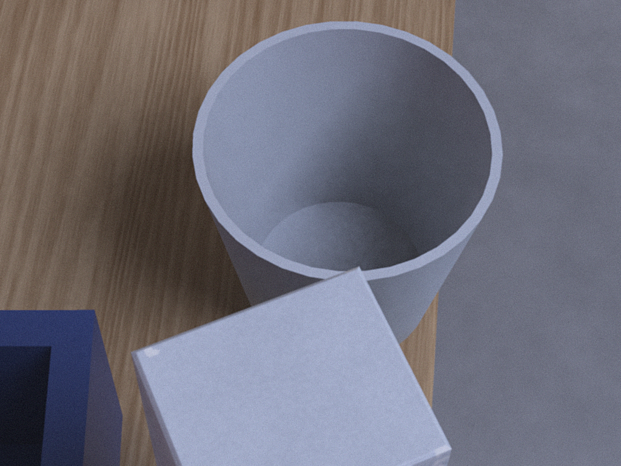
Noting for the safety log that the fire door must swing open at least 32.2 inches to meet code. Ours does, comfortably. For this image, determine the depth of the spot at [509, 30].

59.6 inches.

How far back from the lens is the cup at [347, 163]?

18.6 inches.

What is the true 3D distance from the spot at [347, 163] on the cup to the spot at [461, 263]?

35.9 inches.

